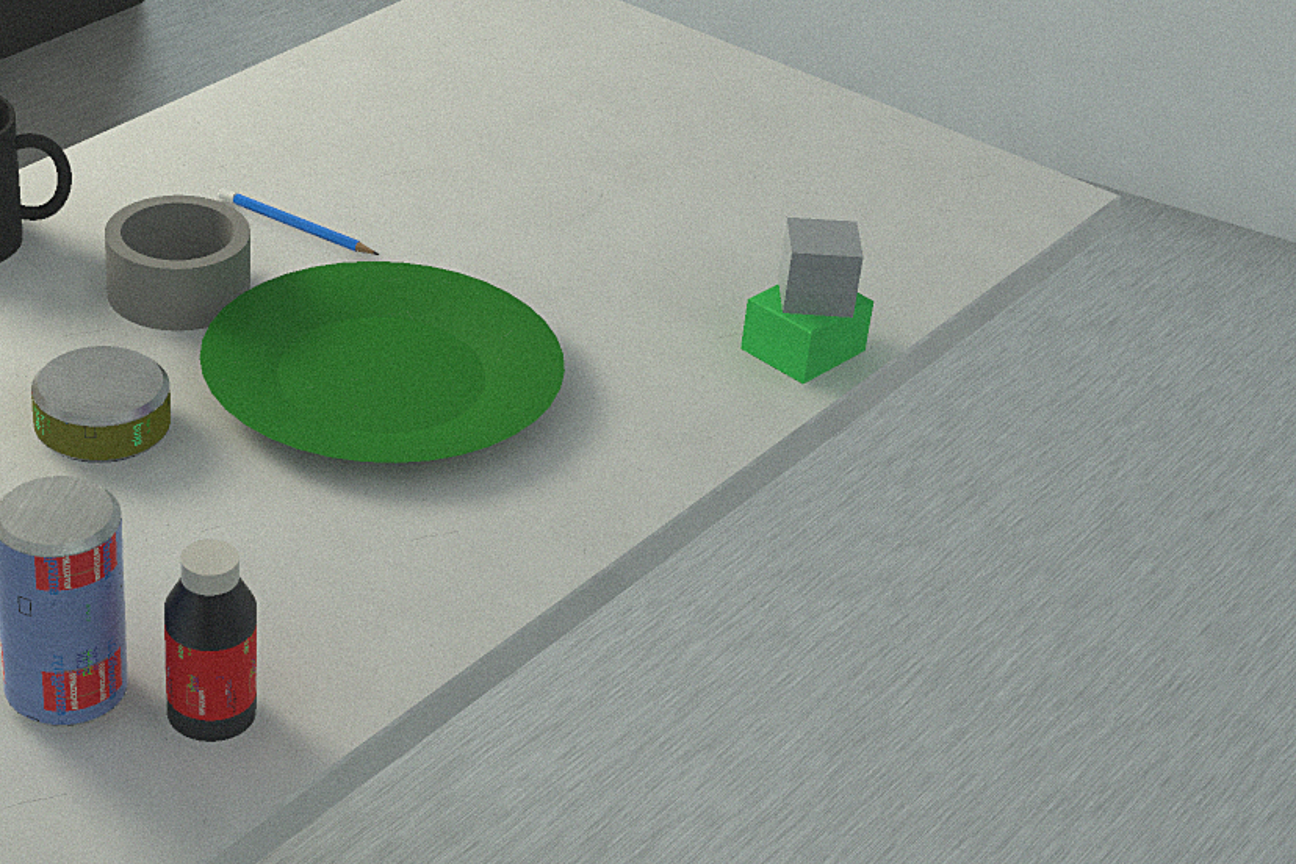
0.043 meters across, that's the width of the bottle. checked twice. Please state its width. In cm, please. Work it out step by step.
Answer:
Physical span = 4.3 cm, as given
There's nothing to calculate: the width is 4.3 cm.
